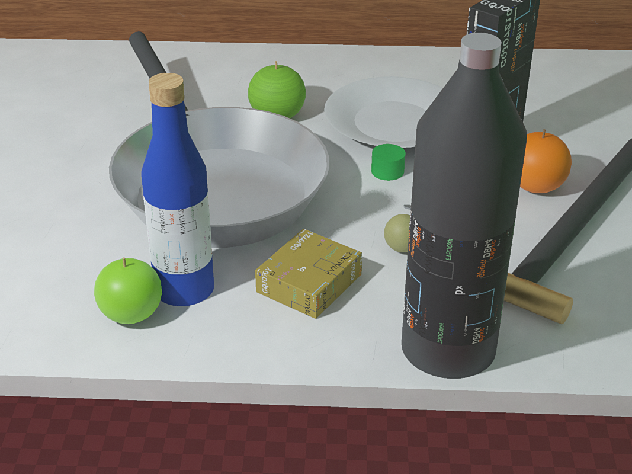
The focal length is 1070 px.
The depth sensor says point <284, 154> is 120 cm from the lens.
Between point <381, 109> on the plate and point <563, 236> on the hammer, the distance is 32.6 cm.
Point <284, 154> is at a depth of 120 cm.
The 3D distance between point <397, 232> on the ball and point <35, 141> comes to 46.2 cm.
